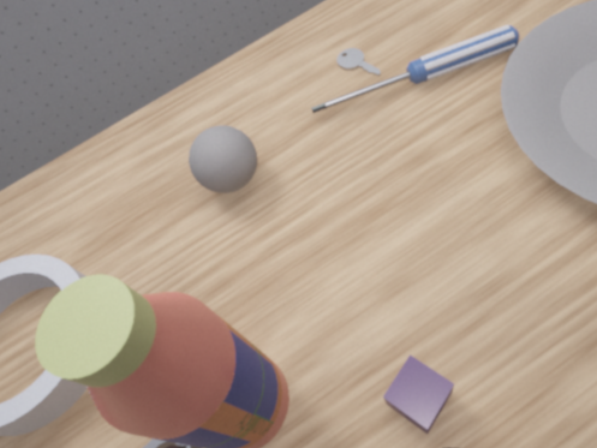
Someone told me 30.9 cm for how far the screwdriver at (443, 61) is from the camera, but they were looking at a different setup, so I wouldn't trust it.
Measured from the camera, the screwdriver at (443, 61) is 32.1 cm away.
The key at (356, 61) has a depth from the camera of 35.4 cm.
